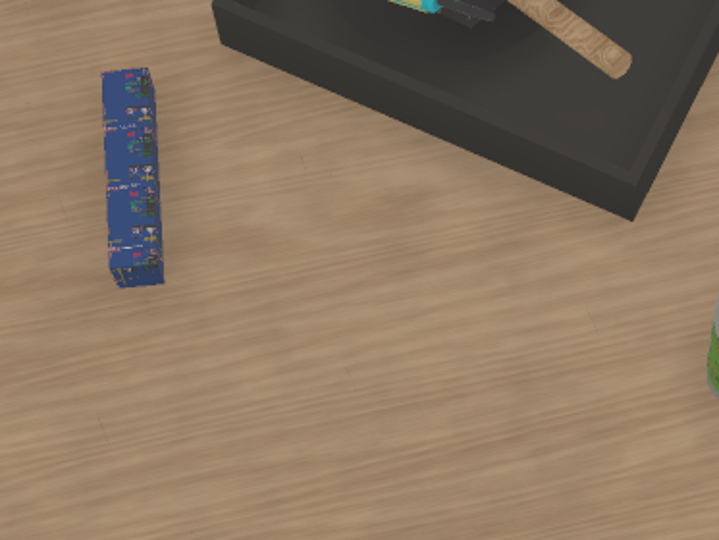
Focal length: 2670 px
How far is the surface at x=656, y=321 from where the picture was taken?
223 centimeters
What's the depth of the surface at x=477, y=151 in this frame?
230 centimeters
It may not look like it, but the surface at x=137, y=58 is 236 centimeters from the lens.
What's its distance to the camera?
236 centimeters
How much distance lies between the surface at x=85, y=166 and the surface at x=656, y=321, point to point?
51 centimeters
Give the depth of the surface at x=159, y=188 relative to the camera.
230 centimeters
